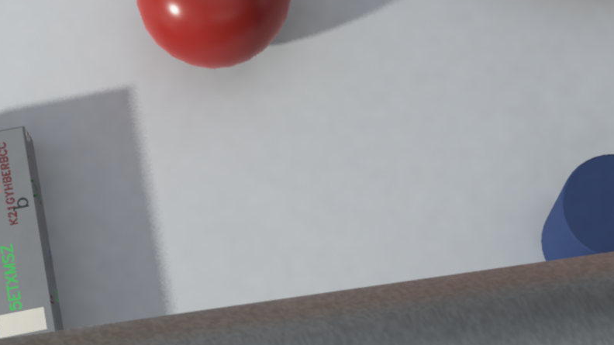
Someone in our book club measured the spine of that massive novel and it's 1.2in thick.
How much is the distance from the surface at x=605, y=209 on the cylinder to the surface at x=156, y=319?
The distance is about 12.9in.
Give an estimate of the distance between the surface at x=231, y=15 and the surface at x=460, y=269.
~5.5in
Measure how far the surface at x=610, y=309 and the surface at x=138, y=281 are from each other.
Estimated: 14.2in.
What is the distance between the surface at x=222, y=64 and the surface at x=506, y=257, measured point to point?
They're about 5.5in apart.
